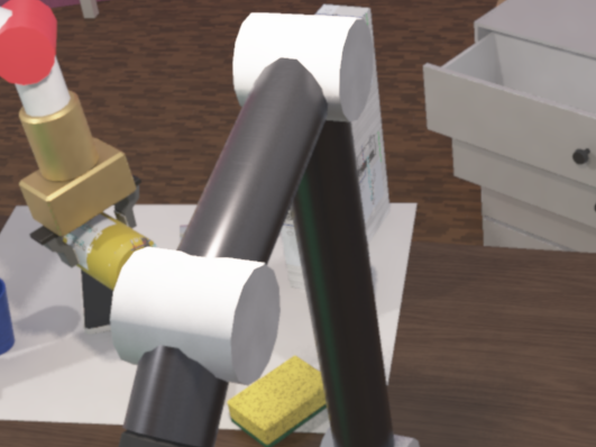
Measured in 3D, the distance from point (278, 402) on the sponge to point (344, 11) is 46.2 cm.
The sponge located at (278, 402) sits 128.8 cm from the camera.
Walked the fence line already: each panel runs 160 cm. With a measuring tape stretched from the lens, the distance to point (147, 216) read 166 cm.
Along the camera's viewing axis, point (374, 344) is 95.4 cm out.
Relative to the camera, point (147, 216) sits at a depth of 166 cm.
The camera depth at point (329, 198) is 85.5 cm.
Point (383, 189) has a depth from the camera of 156.4 cm.
